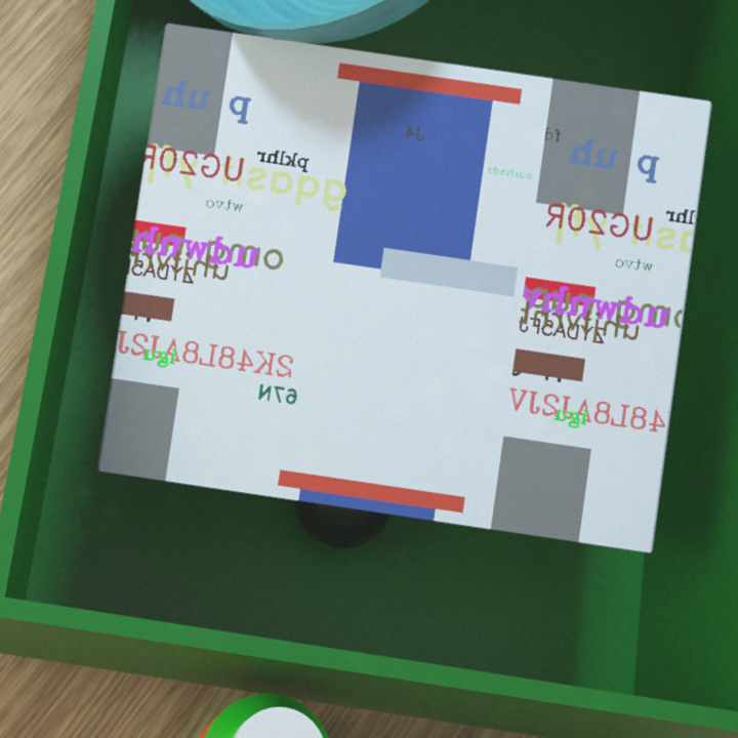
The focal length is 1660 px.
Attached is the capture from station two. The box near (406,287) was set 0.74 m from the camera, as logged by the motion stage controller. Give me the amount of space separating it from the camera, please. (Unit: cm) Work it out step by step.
Depth ~ 74.0 cm (given)
There's nothing to calculate: the depth is 74.0 cm.
